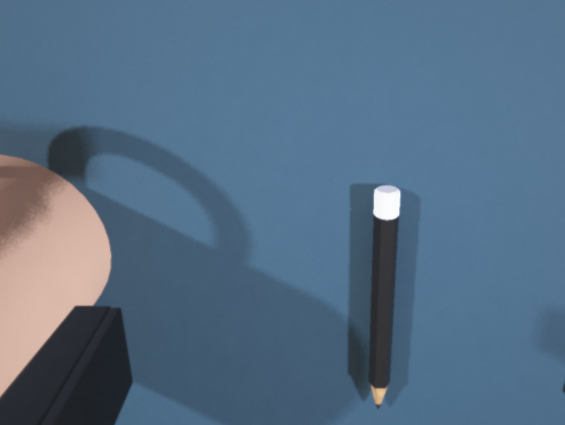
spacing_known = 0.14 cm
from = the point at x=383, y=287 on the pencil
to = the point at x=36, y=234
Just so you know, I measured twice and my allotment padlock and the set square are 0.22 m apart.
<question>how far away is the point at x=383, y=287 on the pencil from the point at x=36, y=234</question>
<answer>Roughly 0.14 m. The 0.14 cm figure must have the wrong number or unit.</answer>
